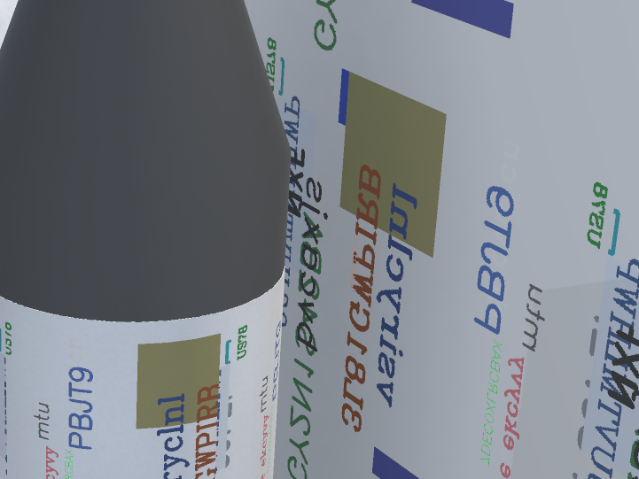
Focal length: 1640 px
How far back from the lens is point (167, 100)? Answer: 280 millimeters.
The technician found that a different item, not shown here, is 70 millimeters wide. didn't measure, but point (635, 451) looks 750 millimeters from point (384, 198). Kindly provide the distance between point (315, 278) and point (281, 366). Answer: 28 millimeters.
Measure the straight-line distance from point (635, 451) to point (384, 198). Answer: 77 millimeters.
